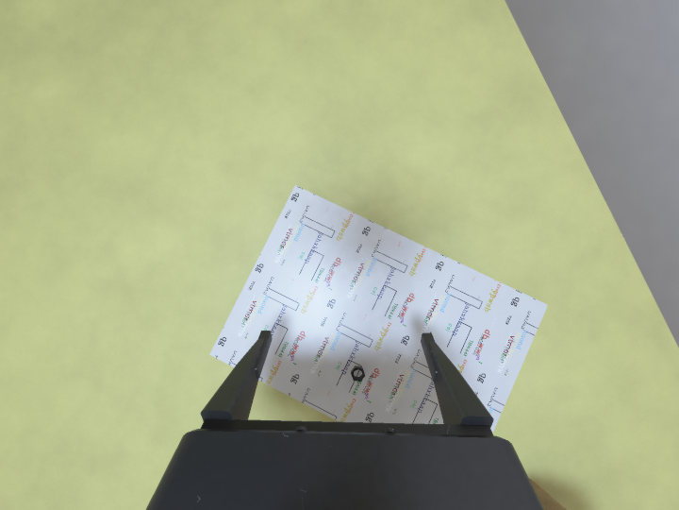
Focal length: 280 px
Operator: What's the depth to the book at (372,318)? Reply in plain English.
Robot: It's 218 mm away.
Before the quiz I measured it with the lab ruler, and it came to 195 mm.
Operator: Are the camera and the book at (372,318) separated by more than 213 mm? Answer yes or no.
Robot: No
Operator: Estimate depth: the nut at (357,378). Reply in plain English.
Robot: It's 190 mm away.
